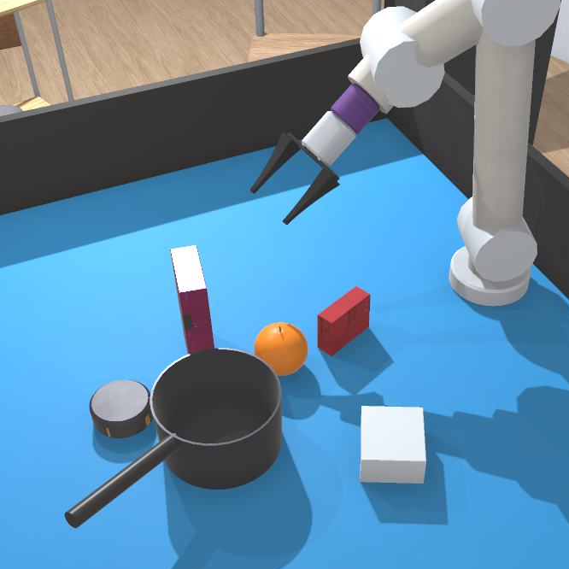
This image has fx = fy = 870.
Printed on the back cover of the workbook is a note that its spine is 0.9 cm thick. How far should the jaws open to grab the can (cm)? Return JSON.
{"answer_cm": 8.1}

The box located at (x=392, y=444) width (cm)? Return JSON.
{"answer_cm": 8.3}

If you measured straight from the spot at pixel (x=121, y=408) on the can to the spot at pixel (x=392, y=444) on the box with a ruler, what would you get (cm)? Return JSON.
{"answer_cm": 37.3}

